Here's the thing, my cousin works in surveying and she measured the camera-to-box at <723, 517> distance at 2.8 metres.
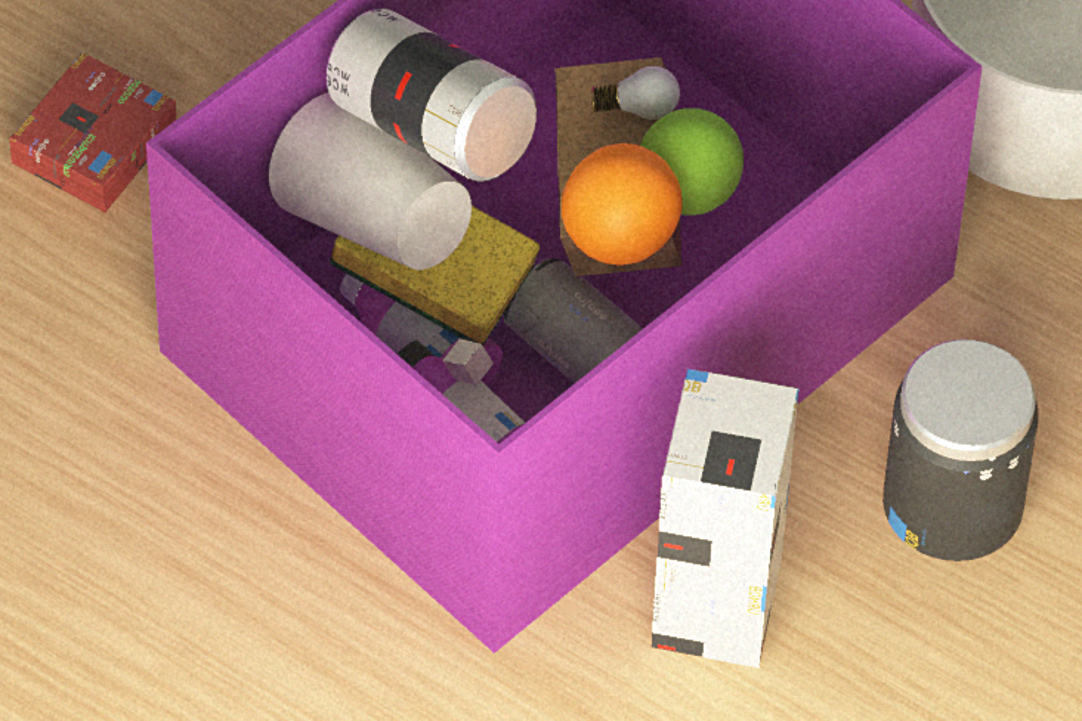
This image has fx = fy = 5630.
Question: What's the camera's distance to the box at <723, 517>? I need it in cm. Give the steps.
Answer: Distance from the camera = 280.0 cm (as stated)
Answer: 280.0 cm
